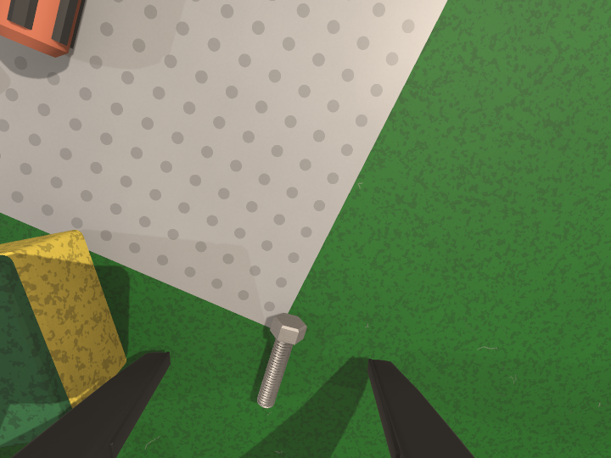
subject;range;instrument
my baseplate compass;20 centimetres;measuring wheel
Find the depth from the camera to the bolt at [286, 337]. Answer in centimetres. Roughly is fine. 14 centimetres.
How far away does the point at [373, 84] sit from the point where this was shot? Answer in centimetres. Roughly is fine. 13 centimetres.
